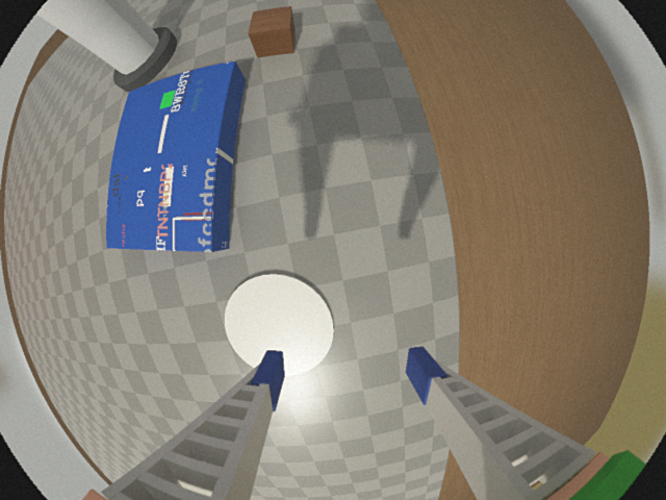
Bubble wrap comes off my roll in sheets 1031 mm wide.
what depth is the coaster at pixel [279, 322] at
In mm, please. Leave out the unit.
179
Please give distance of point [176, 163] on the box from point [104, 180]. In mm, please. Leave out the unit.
141
